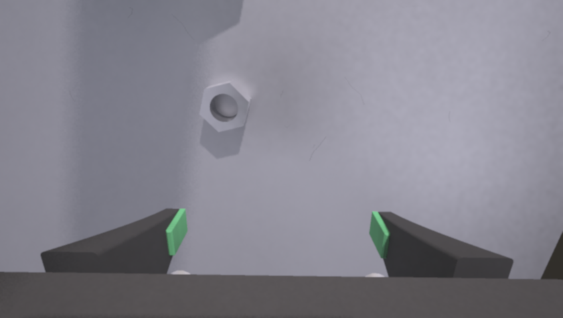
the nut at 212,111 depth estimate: 0.176m.
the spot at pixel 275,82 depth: 0.179m.
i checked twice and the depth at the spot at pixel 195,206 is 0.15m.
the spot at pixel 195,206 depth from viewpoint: 0.15m.
